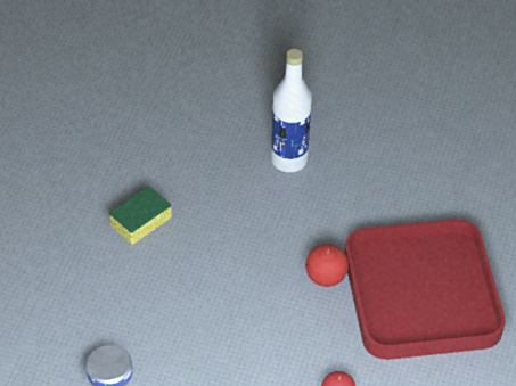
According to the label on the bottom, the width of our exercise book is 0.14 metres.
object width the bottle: 0.07 metres
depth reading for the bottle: 2.97 metres
